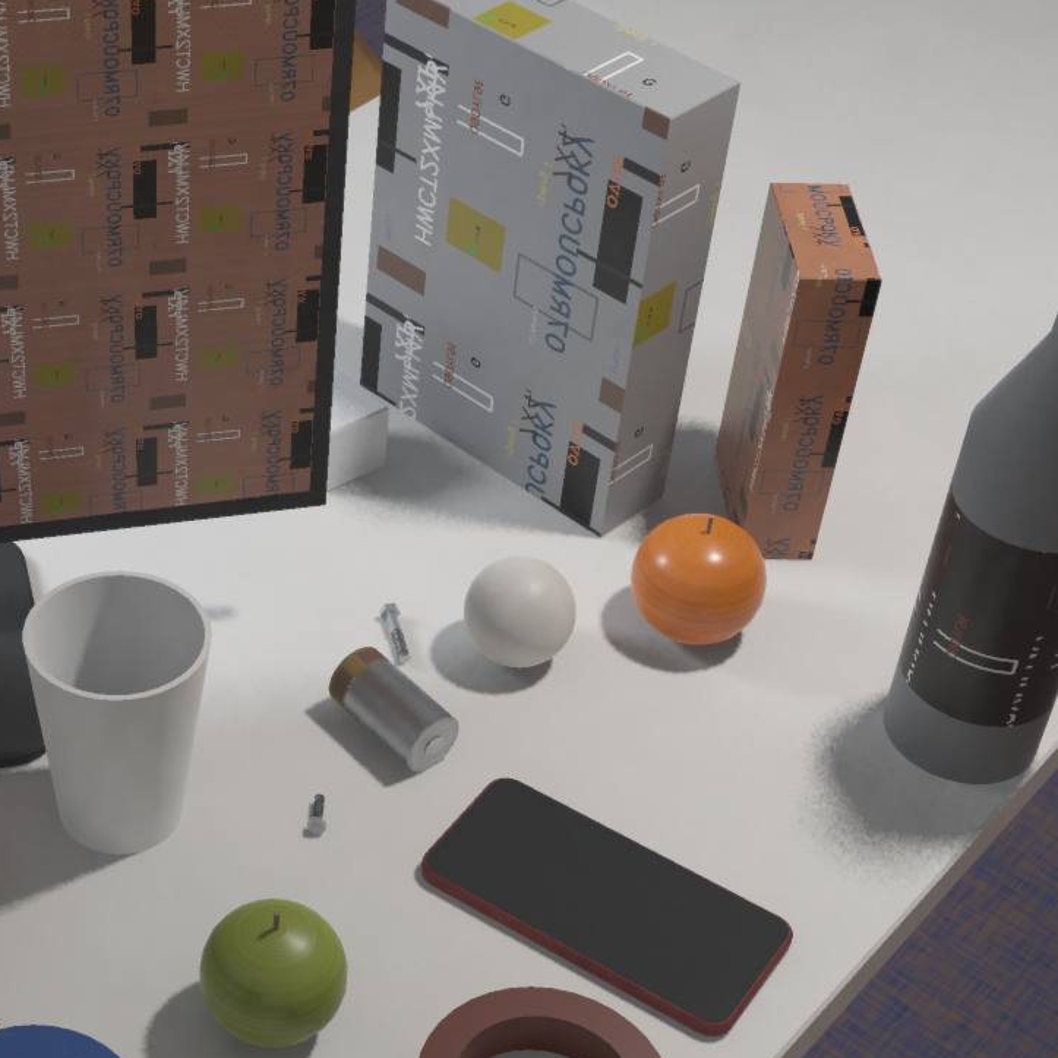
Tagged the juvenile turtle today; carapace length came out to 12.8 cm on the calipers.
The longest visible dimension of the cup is 12.9 cm.
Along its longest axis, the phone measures 15.9 cm.
